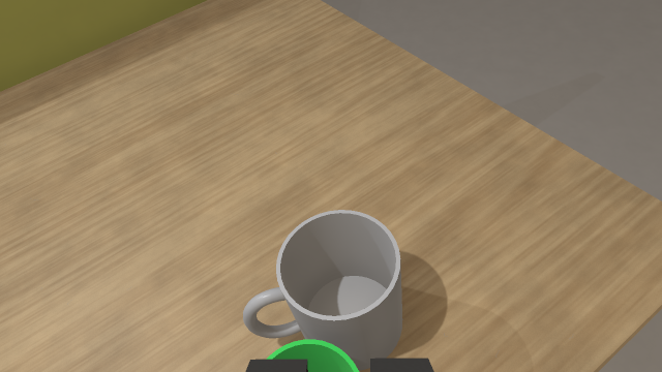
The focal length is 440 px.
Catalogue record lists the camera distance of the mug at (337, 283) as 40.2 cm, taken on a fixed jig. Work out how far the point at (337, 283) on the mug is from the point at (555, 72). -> About 140.7 cm.
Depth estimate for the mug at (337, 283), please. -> 40.2 cm.
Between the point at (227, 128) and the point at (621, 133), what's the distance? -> About 121.4 cm.
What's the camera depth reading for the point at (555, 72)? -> About 148.6 cm.
